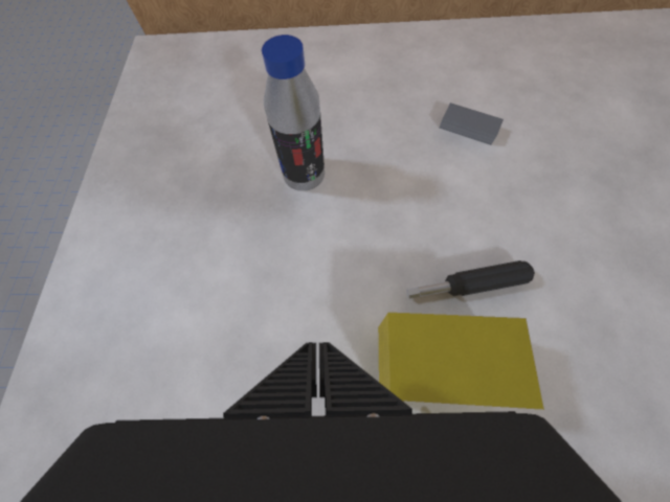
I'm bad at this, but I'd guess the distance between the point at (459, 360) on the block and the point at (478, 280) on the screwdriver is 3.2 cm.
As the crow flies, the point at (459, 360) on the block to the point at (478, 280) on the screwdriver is 9.3 cm.
